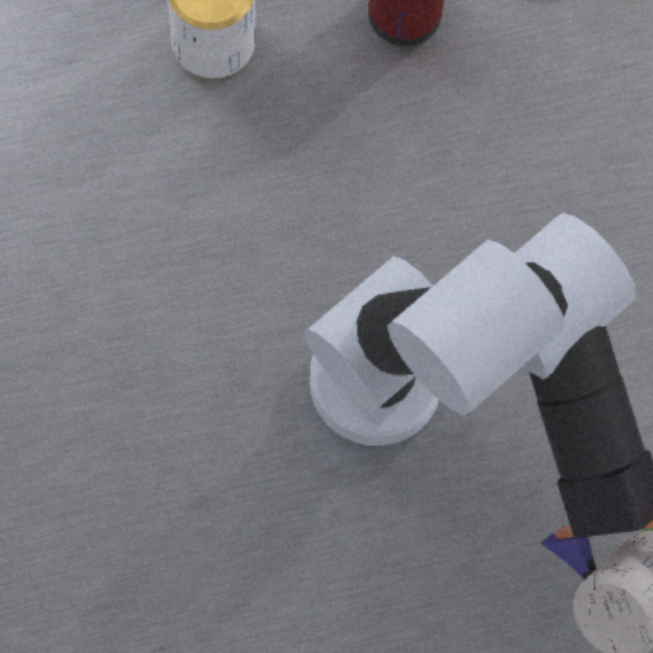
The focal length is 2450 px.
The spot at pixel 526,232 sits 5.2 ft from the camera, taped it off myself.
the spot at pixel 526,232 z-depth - 5.2 ft
